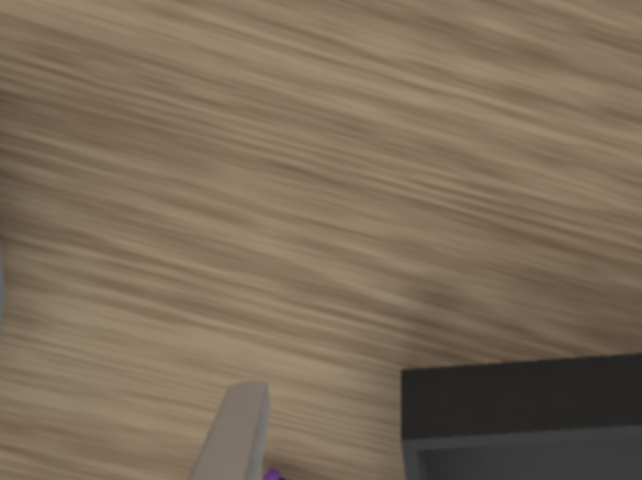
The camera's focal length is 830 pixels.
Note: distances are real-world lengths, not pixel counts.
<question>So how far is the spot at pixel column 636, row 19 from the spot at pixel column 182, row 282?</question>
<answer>approx 161 millimeters</answer>
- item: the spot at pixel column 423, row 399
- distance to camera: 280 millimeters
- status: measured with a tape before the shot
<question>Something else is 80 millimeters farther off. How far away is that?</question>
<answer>That would be 360 millimeters.</answer>
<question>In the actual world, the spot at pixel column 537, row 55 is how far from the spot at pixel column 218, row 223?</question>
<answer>112 millimeters</answer>
